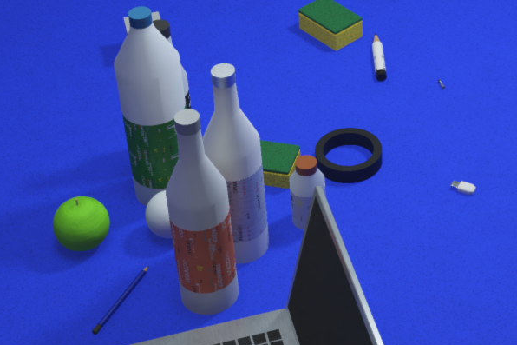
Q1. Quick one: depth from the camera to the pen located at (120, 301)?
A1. 1.71 m

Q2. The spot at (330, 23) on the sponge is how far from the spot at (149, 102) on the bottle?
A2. 0.49 m

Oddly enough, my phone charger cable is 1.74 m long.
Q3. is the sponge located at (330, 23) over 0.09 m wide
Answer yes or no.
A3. no

